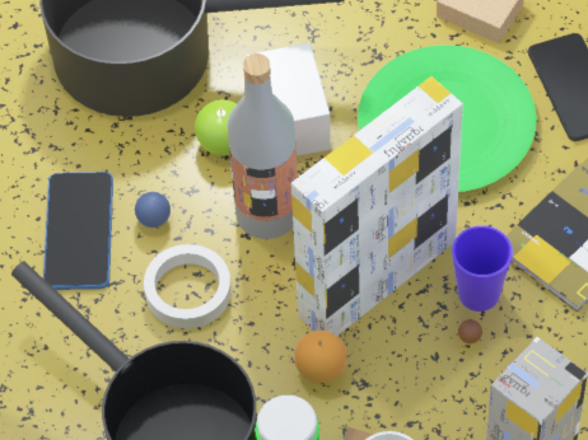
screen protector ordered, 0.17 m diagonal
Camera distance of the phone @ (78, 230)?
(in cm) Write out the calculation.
Actual size ≈ 7.7 cm
Edges: (46, 229), (111, 231)
Apparent size = √((111 − 46)² + (231 − 229)²) = 65 px
Focal length ≈ 2440 px
Depth = focal length × actual size / apparent size = 2440 × 7.7 / 65 = 289.0 cm
